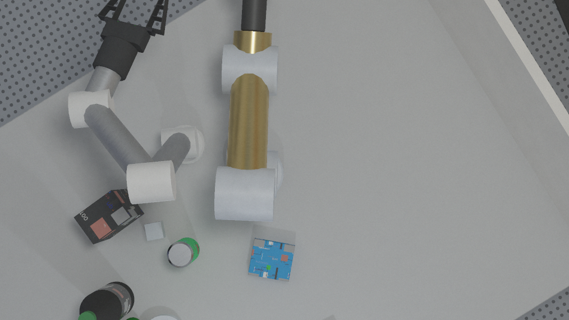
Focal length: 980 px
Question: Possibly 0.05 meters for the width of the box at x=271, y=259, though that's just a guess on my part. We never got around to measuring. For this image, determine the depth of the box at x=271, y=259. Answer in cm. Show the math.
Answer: Physical size ≈ 8.4 cm
Edge pixels: (251, 256), (291, 263)
Size in the image = √((291 - 251)² + (263 - 256)²) = 41 px
Depth = focal length · physical size / size in the image = 980 · 8.4 / 41 = 200.8 cm
